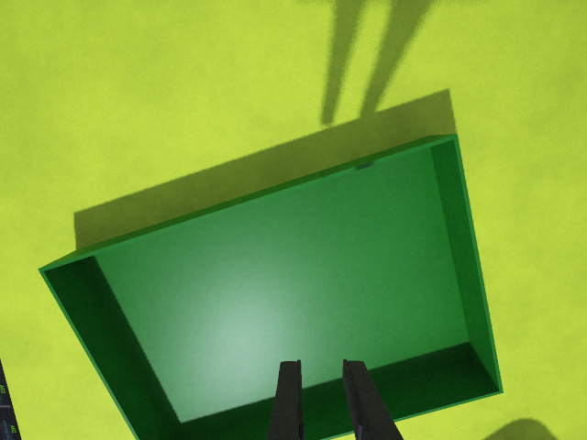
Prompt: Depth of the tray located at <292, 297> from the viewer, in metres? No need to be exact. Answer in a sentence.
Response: It's about 0.22 m away.

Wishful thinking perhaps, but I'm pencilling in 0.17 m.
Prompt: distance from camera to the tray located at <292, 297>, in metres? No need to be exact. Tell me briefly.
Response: Around 0.22 m.

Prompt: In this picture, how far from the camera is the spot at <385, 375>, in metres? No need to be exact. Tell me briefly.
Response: Maybe 0.24 m.

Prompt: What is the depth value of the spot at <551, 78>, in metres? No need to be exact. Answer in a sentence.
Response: I'd estimate 0.19 m.

